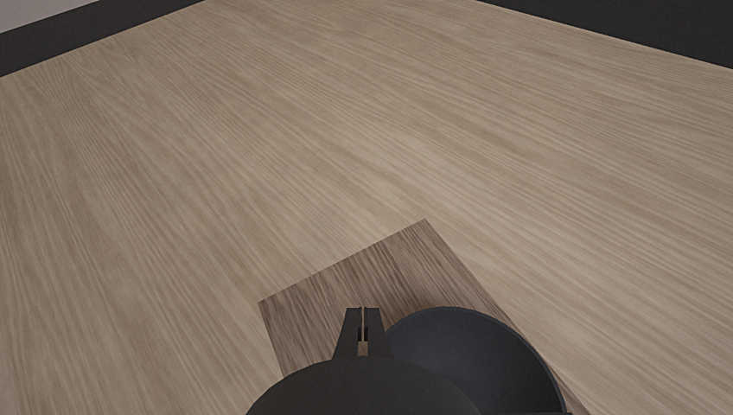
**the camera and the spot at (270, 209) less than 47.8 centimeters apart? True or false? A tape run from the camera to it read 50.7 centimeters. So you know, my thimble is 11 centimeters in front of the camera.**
false

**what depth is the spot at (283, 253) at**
45.7 centimeters

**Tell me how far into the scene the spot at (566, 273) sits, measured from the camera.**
40.5 centimeters

